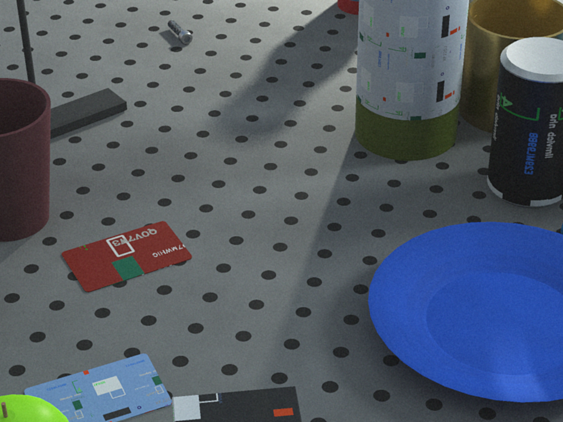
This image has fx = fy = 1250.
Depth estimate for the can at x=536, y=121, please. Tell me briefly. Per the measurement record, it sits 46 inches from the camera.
According to the information above, 46 inches.
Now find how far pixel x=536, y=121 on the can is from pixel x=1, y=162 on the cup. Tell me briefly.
20 inches
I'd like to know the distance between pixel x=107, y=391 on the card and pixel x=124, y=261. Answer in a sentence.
It comes to 7 inches.
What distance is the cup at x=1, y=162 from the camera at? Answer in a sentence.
The camera is 44 inches from the cup at x=1, y=162.
